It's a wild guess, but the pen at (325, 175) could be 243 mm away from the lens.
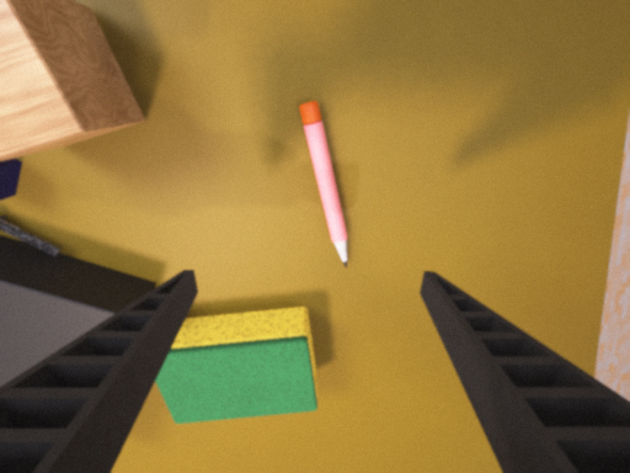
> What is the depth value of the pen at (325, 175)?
About 171 mm.
